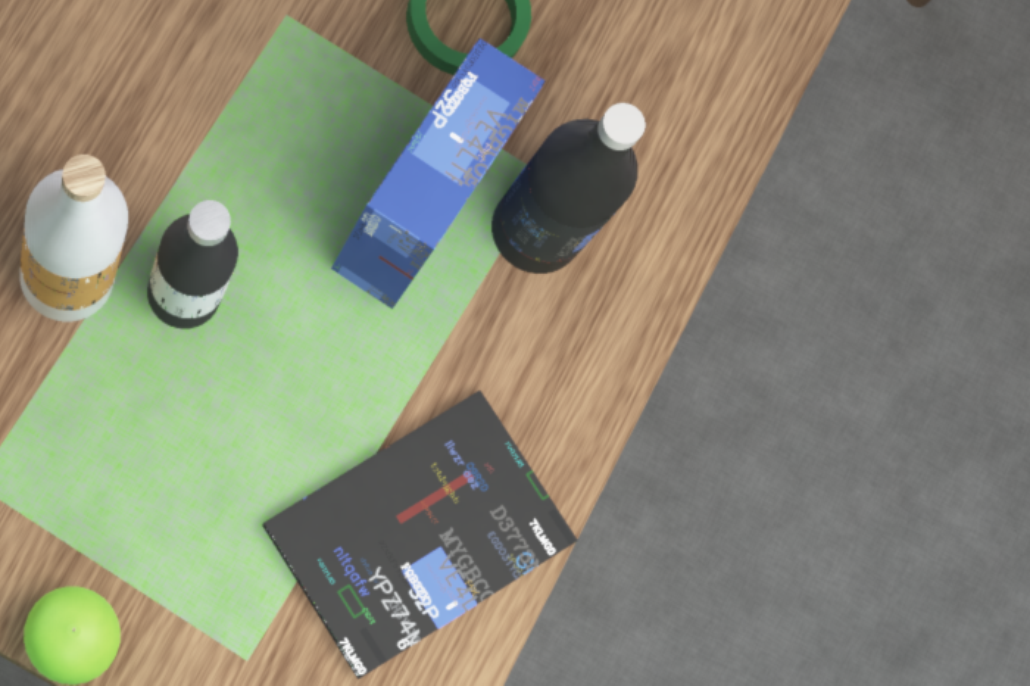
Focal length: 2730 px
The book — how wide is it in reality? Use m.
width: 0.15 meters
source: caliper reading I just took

0.15

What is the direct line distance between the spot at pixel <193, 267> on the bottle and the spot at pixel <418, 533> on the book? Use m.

0.32

